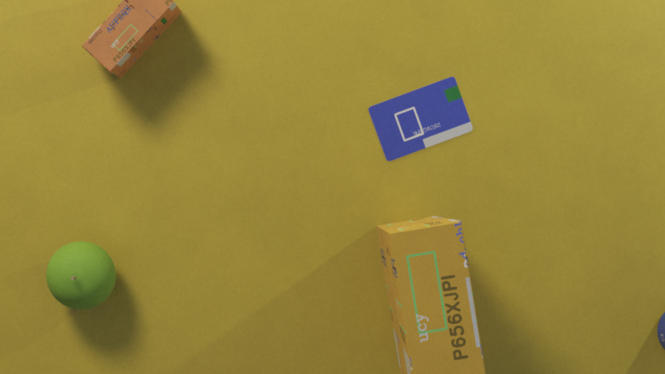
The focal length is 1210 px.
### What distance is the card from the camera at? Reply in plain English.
The z-distance from the camera to the card is 1131 mm.

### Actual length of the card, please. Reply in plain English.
The longest visible dimension of the card is 85 mm.

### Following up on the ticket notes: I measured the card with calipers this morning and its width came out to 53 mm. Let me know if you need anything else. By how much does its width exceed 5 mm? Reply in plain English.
That would be 48 mm.

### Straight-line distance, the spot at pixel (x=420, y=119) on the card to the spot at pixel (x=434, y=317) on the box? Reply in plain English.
The 3D distance between the spot at pixel (x=420, y=119) on the card and the spot at pixel (x=434, y=317) on the box comes to 272 mm.

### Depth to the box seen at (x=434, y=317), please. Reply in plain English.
The camera is separated from the box seen at (x=434, y=317) by 916 mm.

